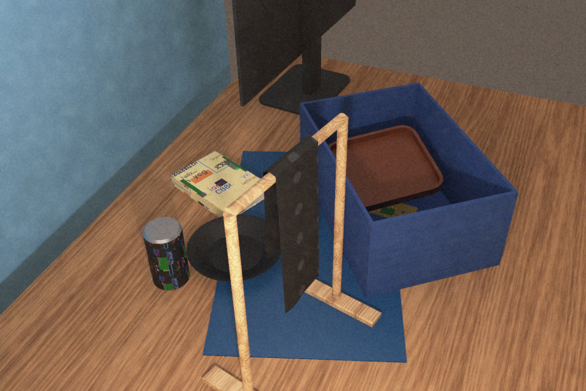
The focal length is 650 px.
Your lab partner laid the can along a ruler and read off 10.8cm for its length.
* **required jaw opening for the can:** 5.3cm.
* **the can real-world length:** 10.8cm.
